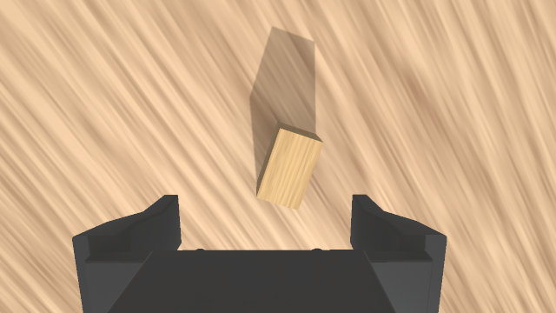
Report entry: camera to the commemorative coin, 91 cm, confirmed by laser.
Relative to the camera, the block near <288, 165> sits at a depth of 20.1 cm.
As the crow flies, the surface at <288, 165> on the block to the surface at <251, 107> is 4.9 cm.
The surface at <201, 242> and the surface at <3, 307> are 15.6 cm apart.
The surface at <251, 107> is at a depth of 22.1 cm.
